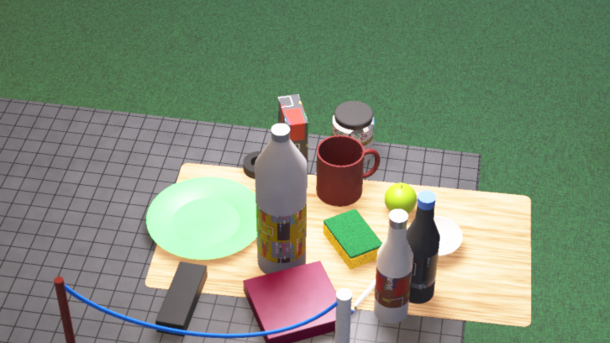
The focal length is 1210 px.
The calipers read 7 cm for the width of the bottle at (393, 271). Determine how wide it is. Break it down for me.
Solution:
Physical size ~ 7.0 cm (given)
So the width is 7.0 cm.
